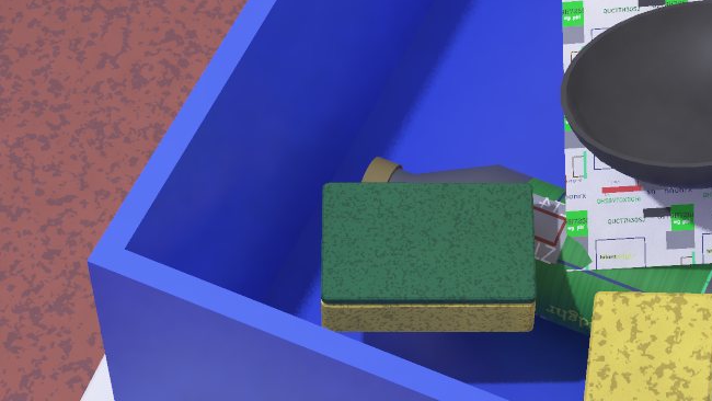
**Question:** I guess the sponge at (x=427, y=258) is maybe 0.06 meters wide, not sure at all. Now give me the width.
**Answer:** Roughly 0.08 meters.

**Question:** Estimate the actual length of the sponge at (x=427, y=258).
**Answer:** Roughly 0.11 meters.

